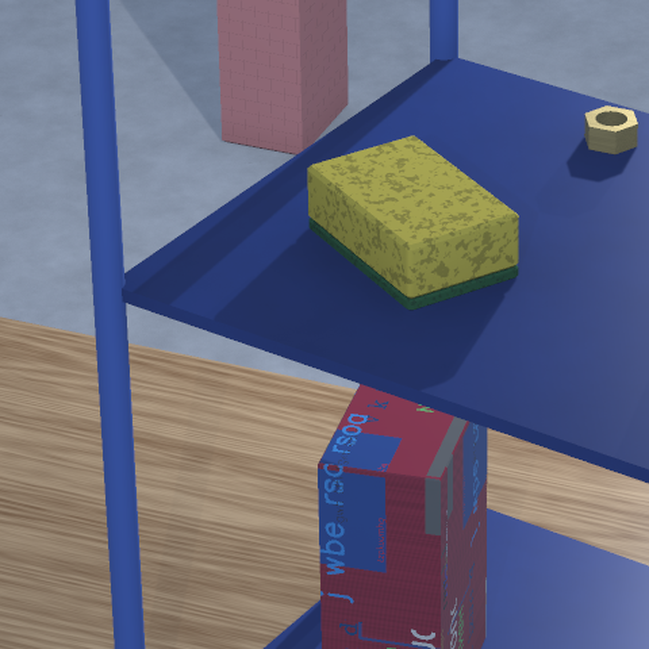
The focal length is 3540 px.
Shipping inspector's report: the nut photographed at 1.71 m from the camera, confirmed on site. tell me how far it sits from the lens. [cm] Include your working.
Distance ≈ 171.0 cm (as stated)
There's nothing to calculate: the depth is 171.0 cm.
